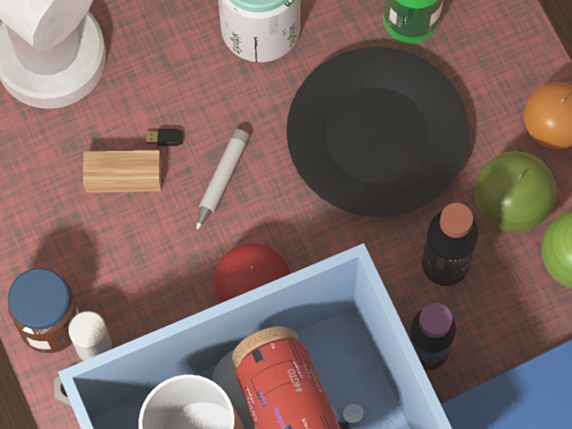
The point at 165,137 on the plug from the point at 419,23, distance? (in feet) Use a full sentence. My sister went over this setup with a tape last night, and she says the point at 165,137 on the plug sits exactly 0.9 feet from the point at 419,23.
The point at 165,137 on the plug and the point at 419,23 are 0.9 feet apart.
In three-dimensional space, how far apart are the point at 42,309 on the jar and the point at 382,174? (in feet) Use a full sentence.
The straight-line distance between the point at 42,309 on the jar and the point at 382,174 is 1.2 feet.
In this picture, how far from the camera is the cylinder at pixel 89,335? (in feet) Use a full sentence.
The cylinder at pixel 89,335 has a depth from the camera of 5.7 feet.
